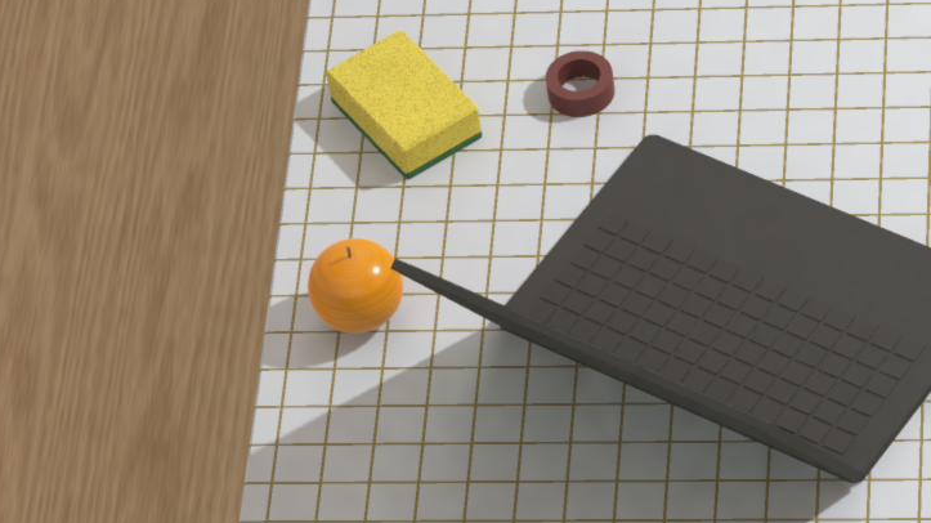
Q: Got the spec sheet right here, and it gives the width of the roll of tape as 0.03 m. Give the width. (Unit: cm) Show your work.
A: Real size = 3.0 cm, as given
Answer: 3.0 cm
